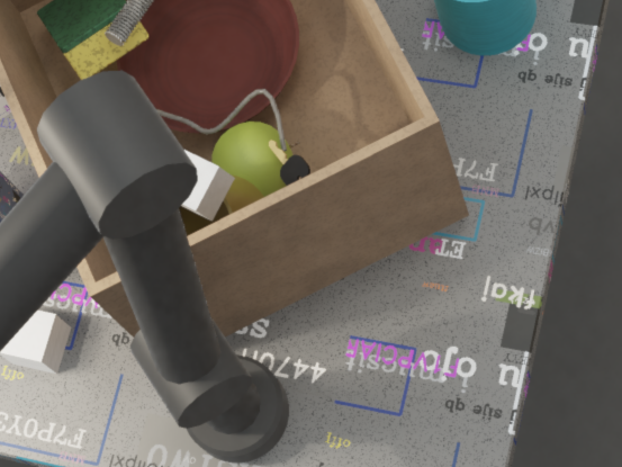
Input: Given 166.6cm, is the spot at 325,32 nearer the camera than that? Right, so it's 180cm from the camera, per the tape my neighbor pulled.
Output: no
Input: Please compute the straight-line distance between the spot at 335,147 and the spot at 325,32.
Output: It comes to 12.9cm.
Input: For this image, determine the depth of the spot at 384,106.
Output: Depth: 176.1cm.
